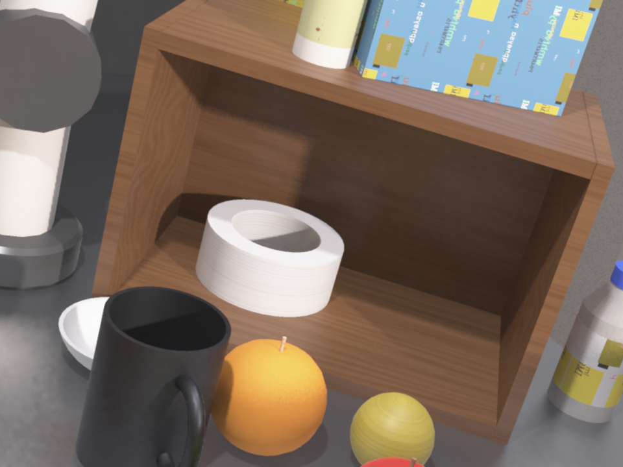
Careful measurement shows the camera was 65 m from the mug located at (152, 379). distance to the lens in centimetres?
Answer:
65 m can't be right. It looks like about 64.8 centimeters.
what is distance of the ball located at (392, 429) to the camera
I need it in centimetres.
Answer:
about 72.7 centimeters
